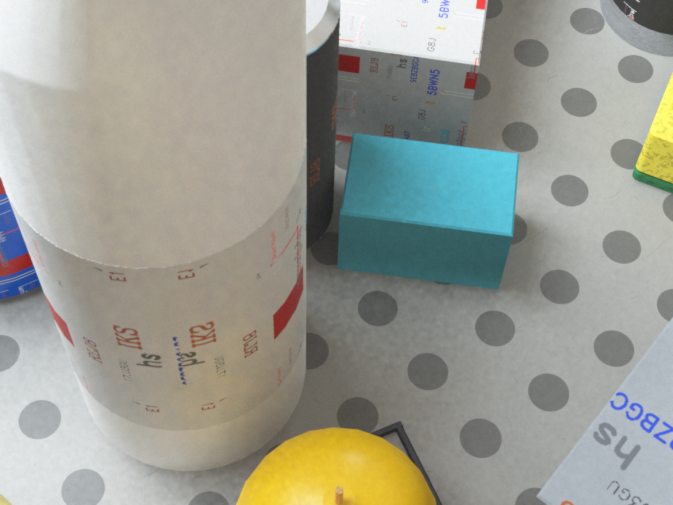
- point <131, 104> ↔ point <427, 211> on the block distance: 22 cm
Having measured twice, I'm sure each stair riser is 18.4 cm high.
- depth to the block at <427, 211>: 48.3 cm
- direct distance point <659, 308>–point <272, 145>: 24.6 cm
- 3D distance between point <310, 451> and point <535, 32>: 25.7 cm
